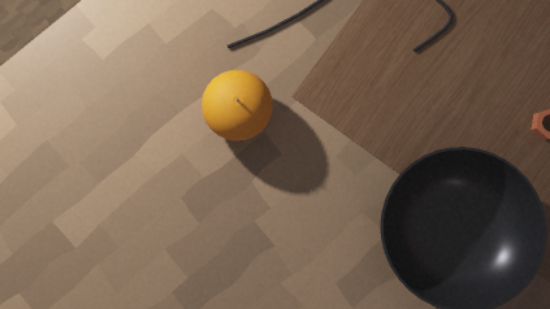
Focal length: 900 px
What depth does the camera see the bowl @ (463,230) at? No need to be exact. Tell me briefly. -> Roughly 1.03 metres.
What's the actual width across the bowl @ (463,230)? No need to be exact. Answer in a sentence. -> My estimate is 0.18 metres.
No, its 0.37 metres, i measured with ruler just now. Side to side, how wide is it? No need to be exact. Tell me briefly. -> 0.37 metres wide.
